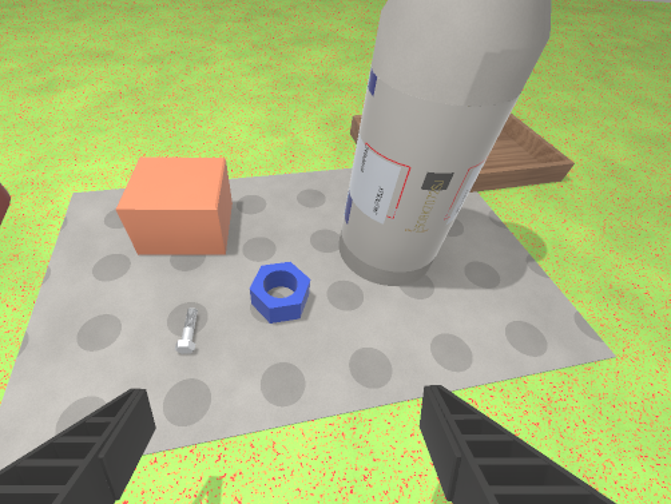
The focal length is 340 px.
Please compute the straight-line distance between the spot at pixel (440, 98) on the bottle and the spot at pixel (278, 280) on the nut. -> approx. 131 mm
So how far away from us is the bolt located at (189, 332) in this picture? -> approx. 181 mm
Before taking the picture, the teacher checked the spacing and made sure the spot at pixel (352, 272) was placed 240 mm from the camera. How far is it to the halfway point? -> 120 mm
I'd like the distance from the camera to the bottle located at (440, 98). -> approx. 145 mm
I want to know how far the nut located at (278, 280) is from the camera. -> approx. 218 mm
